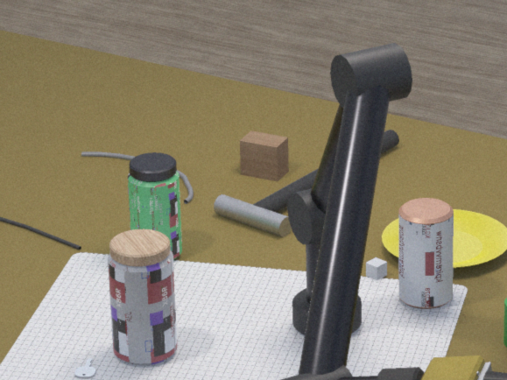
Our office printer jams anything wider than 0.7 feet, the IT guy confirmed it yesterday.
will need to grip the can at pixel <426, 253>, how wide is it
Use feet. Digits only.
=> 0.2
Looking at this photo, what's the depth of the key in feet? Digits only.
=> 9.4
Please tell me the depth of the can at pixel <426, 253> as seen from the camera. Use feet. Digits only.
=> 9.7
